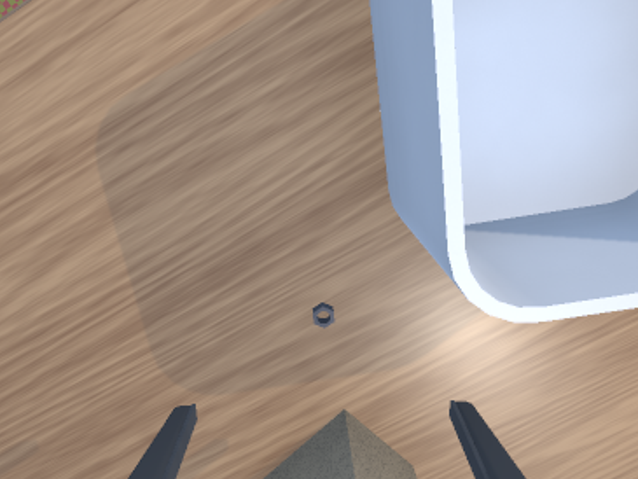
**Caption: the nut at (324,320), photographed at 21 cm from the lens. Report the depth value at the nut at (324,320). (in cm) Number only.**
21

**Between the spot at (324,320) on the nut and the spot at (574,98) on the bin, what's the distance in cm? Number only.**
13.9

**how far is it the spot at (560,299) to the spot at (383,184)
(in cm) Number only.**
8.7

